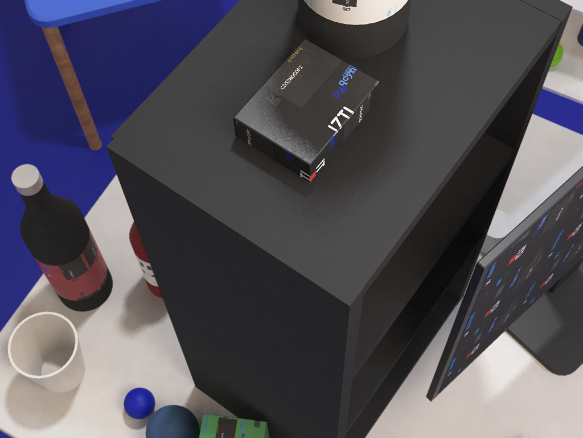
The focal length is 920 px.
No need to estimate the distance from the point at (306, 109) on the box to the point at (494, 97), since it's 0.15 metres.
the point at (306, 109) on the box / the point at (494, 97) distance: 0.15 metres
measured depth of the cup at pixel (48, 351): 1.25 metres
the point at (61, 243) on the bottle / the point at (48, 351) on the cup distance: 0.2 metres
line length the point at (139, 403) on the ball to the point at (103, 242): 0.26 metres
